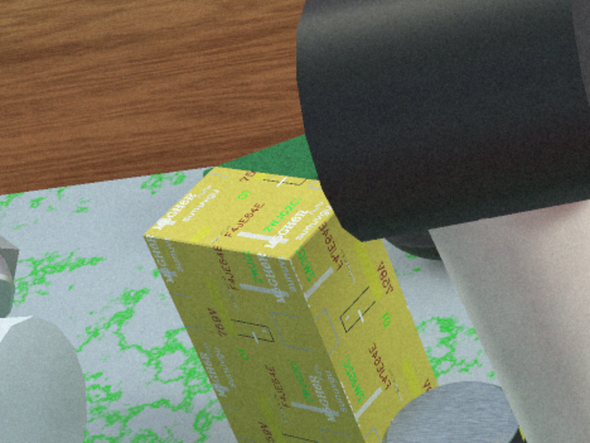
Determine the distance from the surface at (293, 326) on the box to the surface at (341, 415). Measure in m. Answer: approximately 0.064 m
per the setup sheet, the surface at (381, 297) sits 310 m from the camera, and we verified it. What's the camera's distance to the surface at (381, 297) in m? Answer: It looks closer to 1.217 m, so I'd double-check that 310 m.
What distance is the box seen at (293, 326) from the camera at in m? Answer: approximately 1.193 m
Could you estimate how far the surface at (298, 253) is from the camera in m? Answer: approximately 1.161 m
